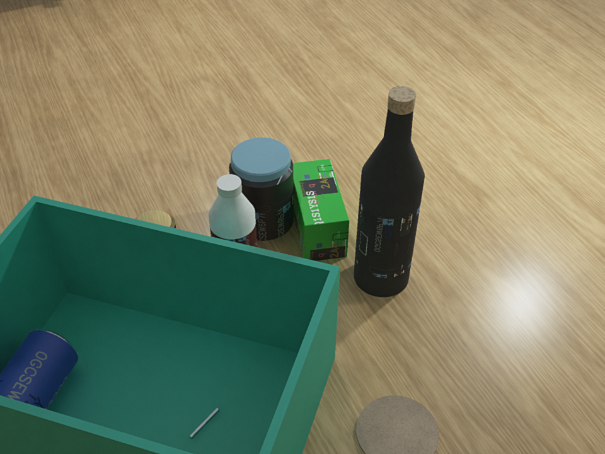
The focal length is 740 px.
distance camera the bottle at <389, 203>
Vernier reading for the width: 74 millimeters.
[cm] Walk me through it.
Actual size ≈ 7.4 cm (your figure)
Opposite edges: (360, 186), (421, 196)
Size in the image = √((421 − 360)² + (196 − 186)²) = 62 px
Distance = focal length × actual size / size in the image = 740 × 7.4 / 62 = 88.3 cm
